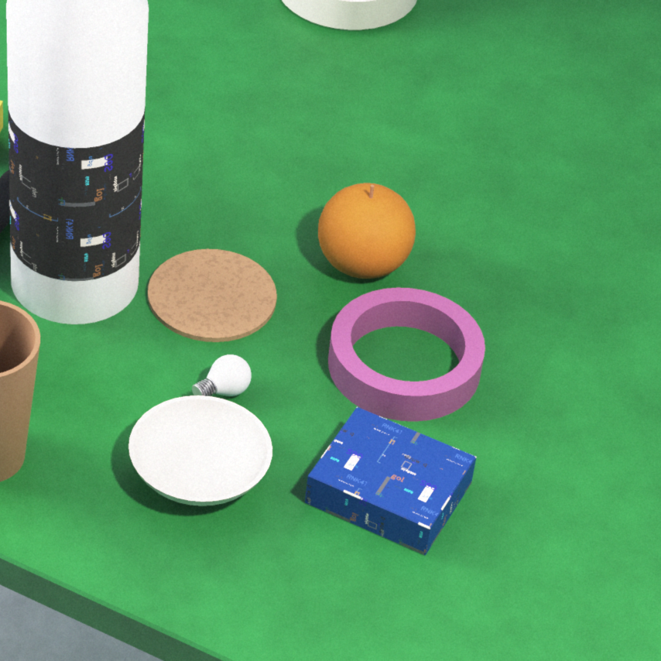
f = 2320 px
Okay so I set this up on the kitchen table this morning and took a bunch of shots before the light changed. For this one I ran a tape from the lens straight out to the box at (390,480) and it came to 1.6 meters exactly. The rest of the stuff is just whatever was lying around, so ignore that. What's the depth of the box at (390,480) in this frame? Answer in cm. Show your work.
Distance from the camera = 160.0 cm (as stated)
Answer: 160.0 cm
